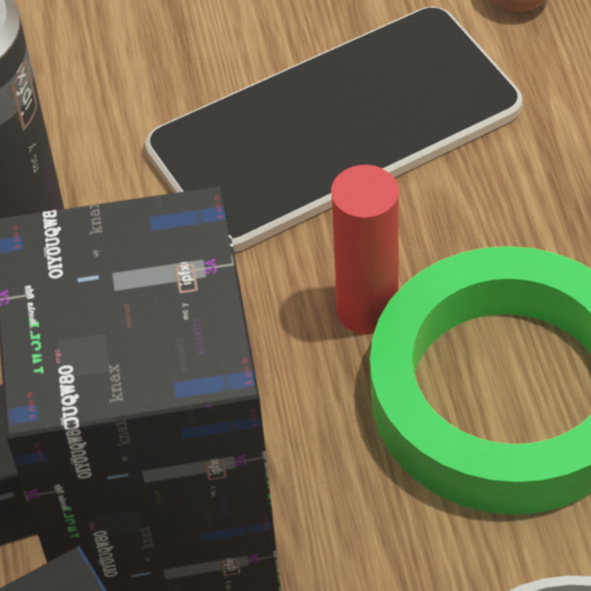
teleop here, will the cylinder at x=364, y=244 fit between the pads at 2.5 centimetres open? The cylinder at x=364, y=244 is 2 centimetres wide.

yep

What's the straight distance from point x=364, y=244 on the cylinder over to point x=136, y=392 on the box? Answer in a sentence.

The 3D distance between point x=364, y=244 on the cylinder and point x=136, y=392 on the box comes to 18.7 centimetres.

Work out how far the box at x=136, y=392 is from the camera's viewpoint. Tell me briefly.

The depth of the box at x=136, y=392 is 39.3 centimetres.

